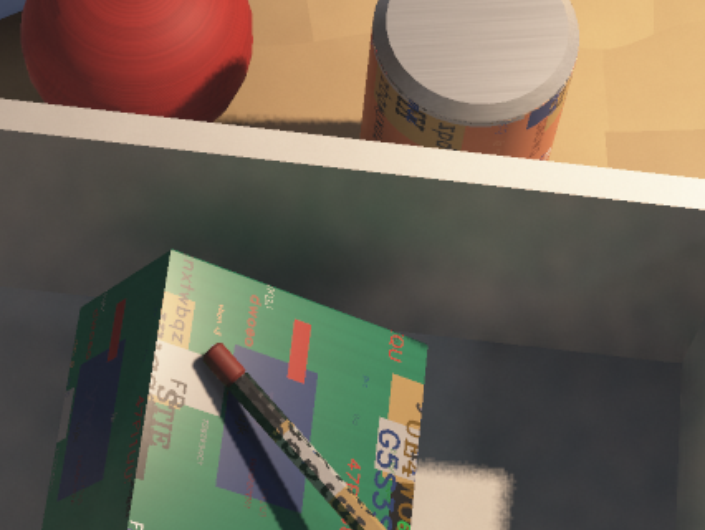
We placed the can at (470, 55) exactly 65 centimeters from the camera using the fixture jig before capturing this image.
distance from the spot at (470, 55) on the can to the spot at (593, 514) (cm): 17
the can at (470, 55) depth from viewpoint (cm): 65
